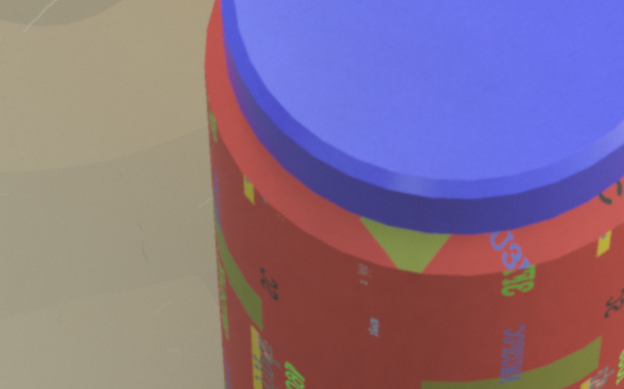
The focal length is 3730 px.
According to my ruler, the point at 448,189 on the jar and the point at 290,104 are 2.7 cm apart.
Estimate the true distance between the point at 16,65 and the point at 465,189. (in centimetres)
It comes to 20.1 cm.
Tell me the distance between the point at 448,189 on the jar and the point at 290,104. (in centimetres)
Straight line: 2.7 cm.
